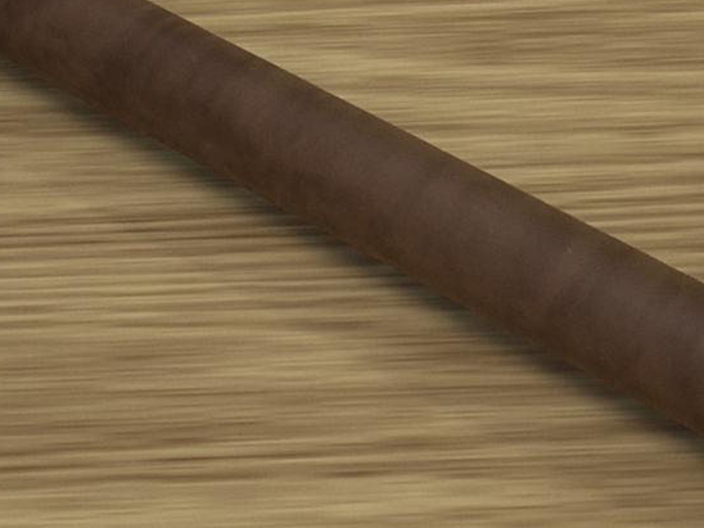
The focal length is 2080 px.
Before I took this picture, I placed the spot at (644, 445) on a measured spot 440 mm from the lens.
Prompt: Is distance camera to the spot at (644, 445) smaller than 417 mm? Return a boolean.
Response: False

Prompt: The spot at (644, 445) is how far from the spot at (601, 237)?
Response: Approximately 45 mm

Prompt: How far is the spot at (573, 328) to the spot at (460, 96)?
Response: Approximately 91 mm

